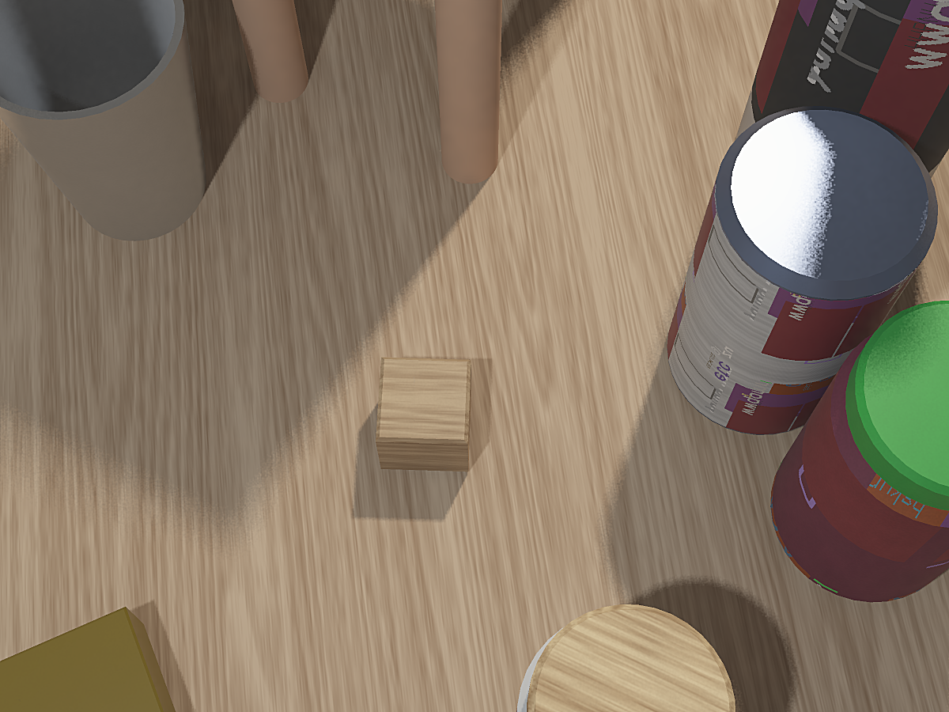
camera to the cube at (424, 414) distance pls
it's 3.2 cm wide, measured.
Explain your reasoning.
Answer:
Real size: about 3.2 cm (as stated)
Edge pixels: (377, 412), (470, 415)
Size in the image = sqrt((470 - 377)^2 + (415 - 412)^2) = 93 px
Focal length: about 1380 px
Depth = focal length * real size / size in the image = 1380 * 3.2 / 93 = 47.5 cm
